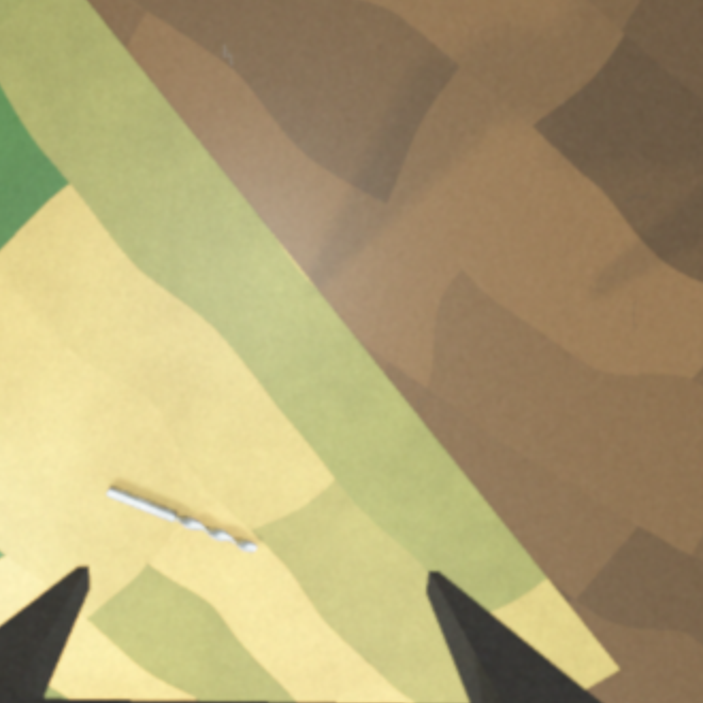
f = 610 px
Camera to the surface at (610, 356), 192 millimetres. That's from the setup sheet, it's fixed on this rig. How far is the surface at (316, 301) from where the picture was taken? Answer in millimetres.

176 millimetres

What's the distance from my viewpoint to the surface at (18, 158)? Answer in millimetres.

156 millimetres

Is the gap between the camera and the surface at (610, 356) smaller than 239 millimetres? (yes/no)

yes

